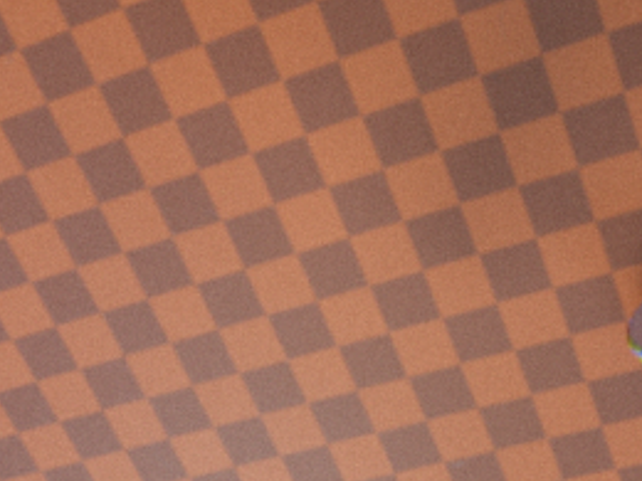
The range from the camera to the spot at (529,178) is 12.7 centimeters.
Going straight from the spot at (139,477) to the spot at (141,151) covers 5.7 centimeters.
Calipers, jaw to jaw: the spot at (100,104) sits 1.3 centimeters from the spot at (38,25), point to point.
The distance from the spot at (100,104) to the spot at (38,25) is 1.3 centimeters.
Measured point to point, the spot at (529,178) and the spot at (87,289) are 6.6 centimeters apart.
